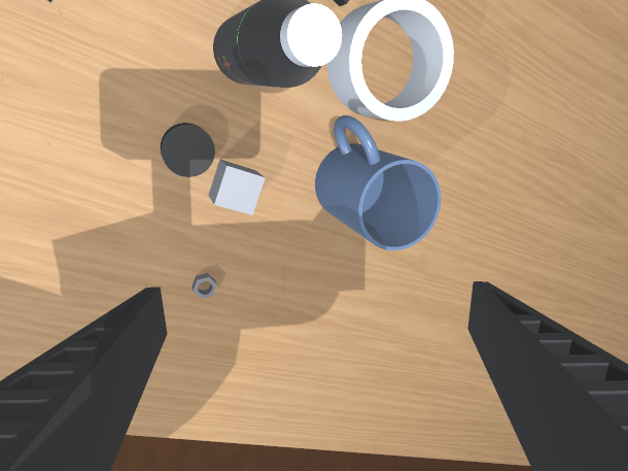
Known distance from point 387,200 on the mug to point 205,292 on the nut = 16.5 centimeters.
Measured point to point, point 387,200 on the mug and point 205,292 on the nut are 16.5 centimeters apart.
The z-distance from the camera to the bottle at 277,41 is 22.3 centimeters.
